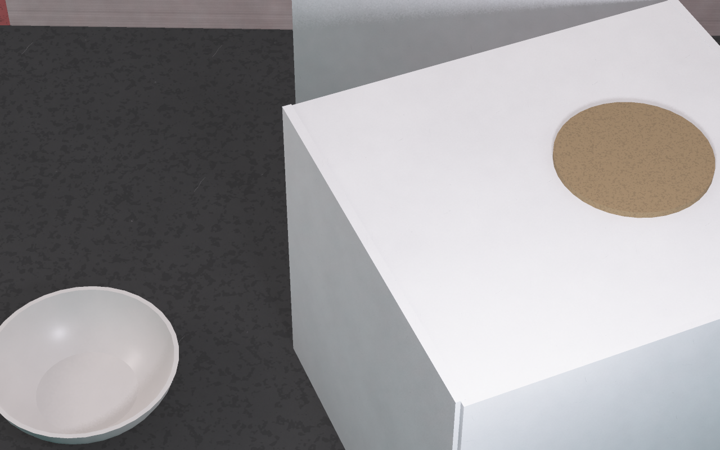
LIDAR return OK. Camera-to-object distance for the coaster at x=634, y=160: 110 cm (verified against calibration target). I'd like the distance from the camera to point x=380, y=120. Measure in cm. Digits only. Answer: 113.5
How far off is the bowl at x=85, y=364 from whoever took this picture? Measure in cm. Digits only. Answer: 131.8
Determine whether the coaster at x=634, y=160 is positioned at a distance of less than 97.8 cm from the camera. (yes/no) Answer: No
